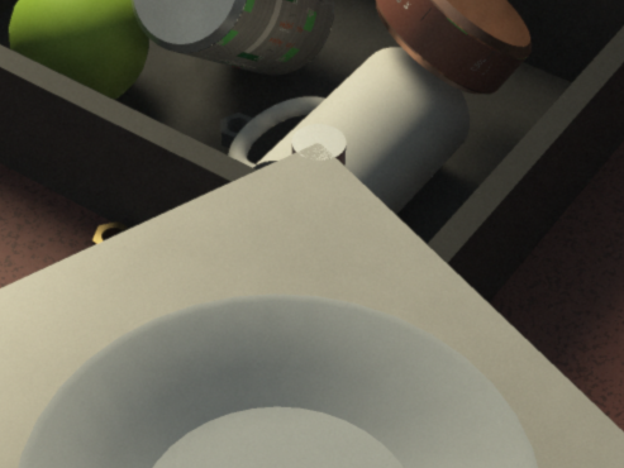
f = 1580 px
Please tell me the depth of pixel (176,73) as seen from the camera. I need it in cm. Roughly 93.8 cm.
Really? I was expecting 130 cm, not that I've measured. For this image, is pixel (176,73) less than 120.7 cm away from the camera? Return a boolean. True
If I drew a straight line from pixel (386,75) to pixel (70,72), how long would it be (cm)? Roughly 17.5 cm.
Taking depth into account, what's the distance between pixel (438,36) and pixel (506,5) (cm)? Roughly 7.4 cm.
